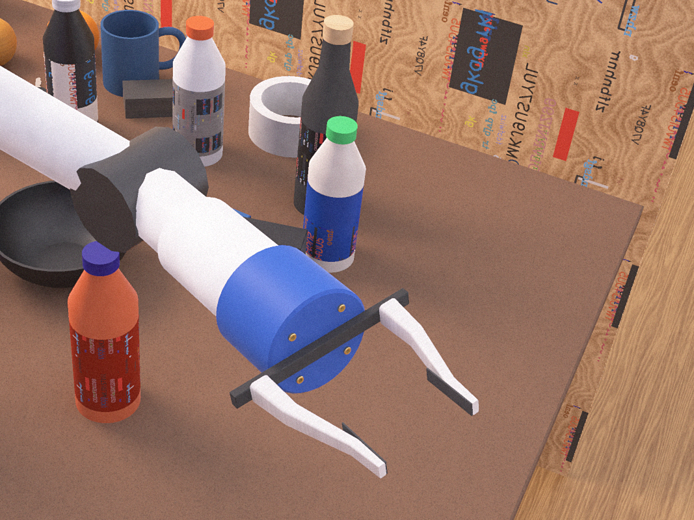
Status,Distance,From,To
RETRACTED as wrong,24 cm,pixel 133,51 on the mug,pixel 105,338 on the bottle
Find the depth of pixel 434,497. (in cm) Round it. 103 cm
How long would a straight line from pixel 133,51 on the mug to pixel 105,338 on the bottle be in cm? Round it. 53 cm
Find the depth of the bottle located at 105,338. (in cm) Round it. 99 cm
